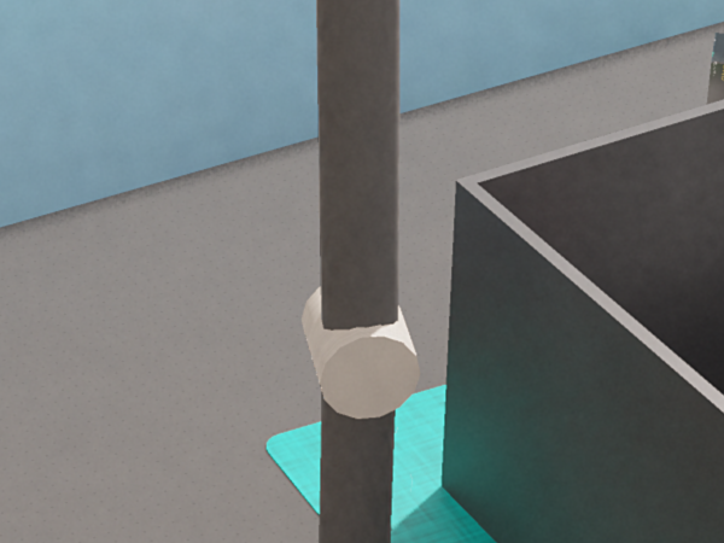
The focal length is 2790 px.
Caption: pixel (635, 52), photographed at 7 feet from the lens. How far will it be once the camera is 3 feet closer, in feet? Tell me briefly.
It works out to 4 feet.

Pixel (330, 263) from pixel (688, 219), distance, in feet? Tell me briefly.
1 foot

